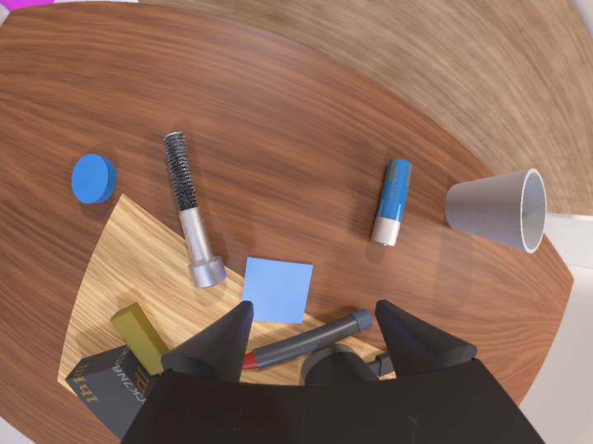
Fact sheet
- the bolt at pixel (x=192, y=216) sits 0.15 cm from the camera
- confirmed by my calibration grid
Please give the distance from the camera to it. That 0.15 cm doesn't fit this picture. I'd estimate 0.147 meters.
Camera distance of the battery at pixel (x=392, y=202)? 0.182 meters
